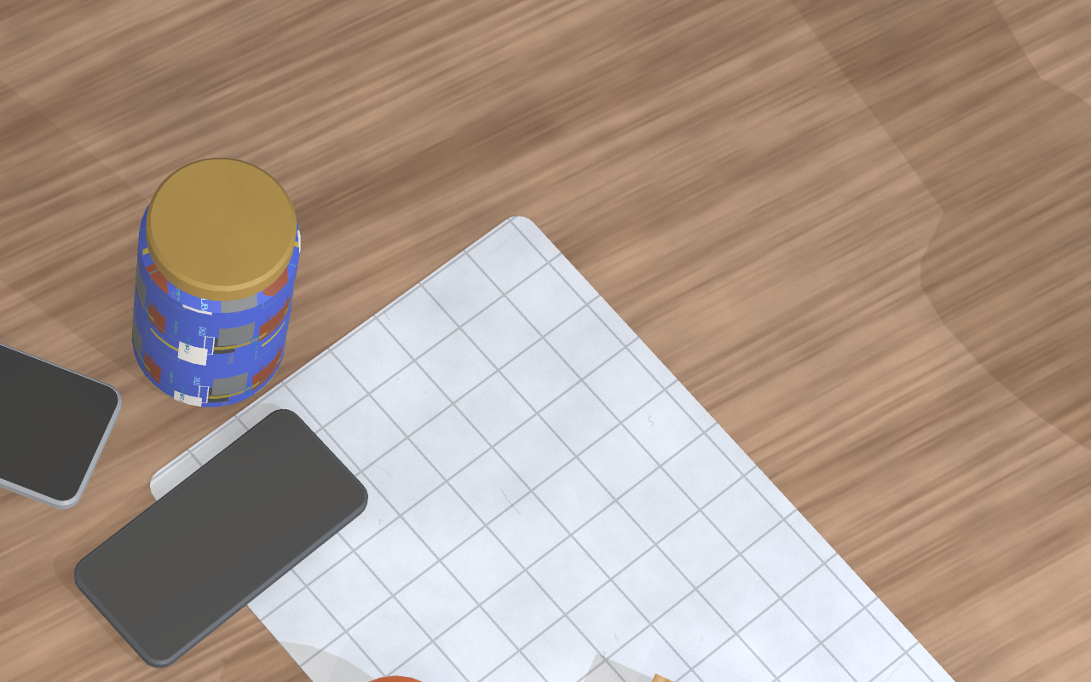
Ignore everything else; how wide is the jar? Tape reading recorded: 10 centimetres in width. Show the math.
True span = 10.0 cm (as stated)
So the width is 10.0 cm.
